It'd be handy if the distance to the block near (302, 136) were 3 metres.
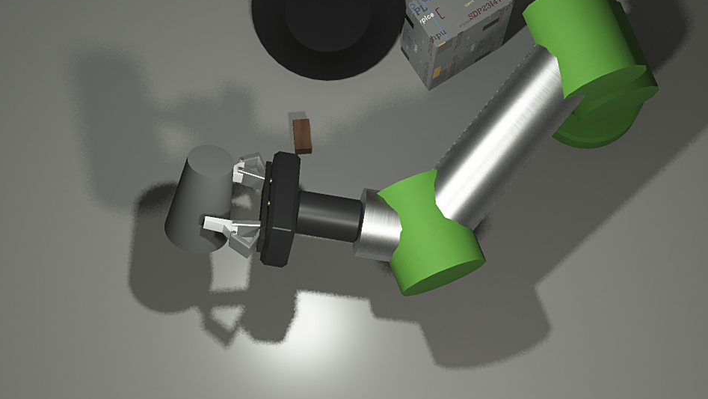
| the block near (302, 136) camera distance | 2.37 metres |
